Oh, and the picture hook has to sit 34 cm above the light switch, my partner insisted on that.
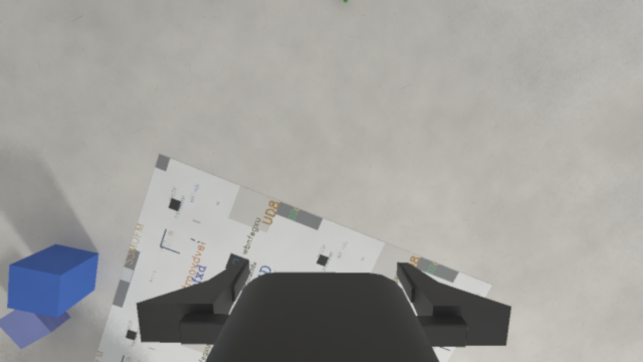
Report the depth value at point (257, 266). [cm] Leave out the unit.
22.7
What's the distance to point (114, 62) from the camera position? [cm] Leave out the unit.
19.4
